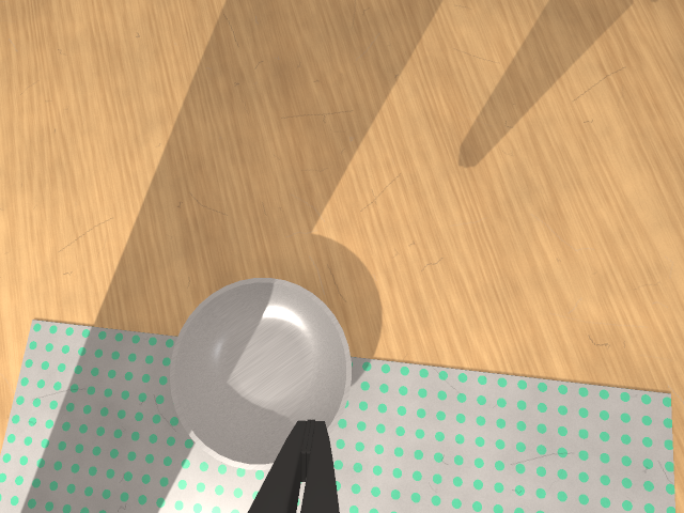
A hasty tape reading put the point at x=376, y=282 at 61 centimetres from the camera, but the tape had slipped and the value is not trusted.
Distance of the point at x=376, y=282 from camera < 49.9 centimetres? yes
